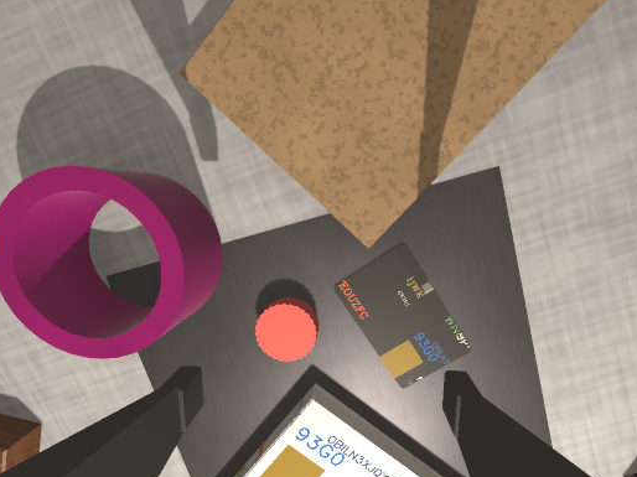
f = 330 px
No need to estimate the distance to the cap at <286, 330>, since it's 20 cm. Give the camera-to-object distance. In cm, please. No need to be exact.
20
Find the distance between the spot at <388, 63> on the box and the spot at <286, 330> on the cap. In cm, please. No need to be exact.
16
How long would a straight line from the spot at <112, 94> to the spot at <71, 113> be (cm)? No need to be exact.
3
